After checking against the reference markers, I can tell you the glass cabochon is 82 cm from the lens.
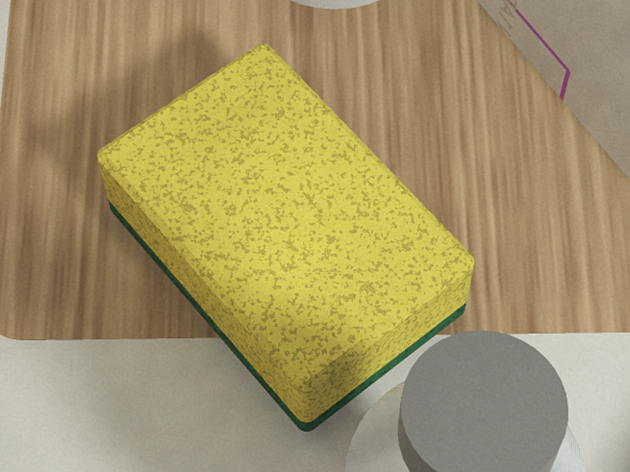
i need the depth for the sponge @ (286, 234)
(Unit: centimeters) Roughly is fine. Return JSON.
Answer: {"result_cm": 41}
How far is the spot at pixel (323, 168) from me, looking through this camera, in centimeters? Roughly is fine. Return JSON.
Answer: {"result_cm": 42}
